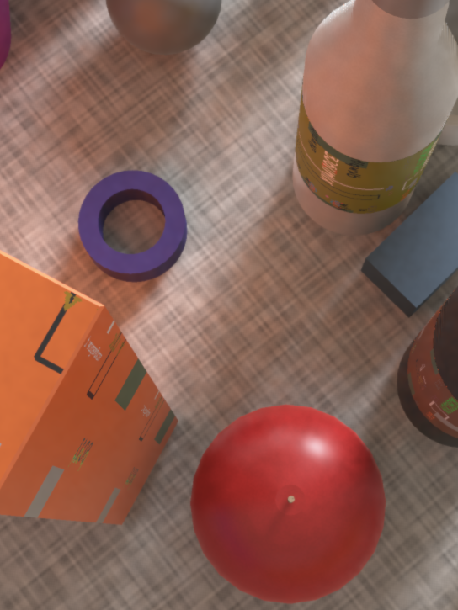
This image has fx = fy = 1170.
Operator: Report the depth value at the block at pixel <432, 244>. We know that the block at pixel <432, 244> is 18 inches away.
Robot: 18 inches.
